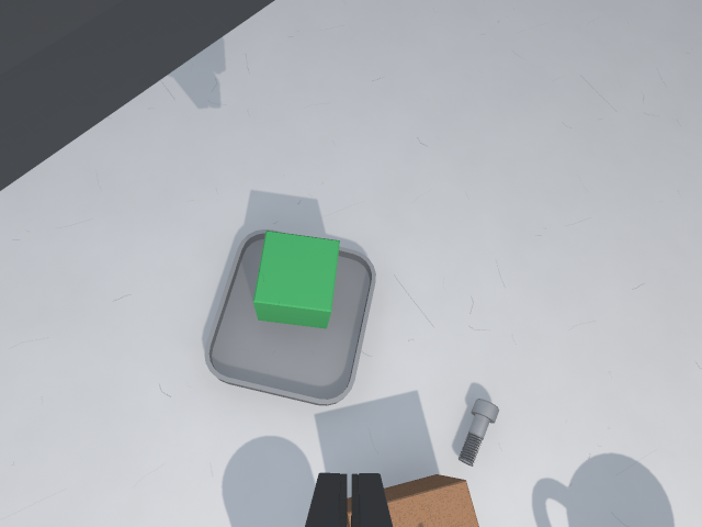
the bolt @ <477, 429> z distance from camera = 36 centimeters
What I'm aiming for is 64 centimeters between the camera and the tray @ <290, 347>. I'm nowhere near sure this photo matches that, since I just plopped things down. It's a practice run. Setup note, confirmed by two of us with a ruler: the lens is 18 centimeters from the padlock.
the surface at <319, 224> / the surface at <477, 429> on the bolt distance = 21 centimeters
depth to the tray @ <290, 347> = 38 centimeters
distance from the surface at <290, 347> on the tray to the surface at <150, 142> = 22 centimeters
